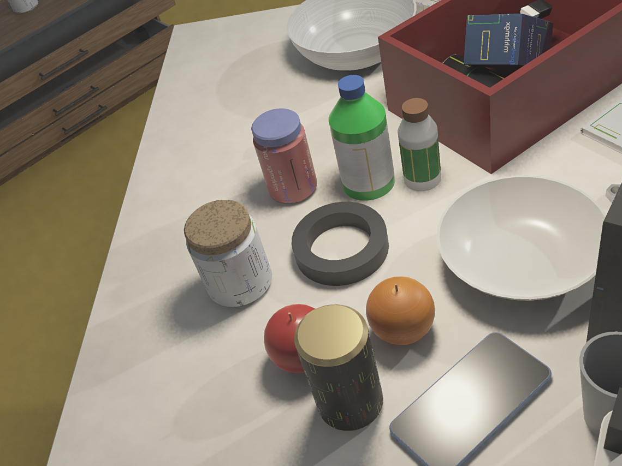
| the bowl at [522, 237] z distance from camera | 32.4in. |
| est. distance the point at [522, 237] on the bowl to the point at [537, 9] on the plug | 14in. |
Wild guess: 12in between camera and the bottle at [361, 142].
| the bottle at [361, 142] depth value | 33.5in. |
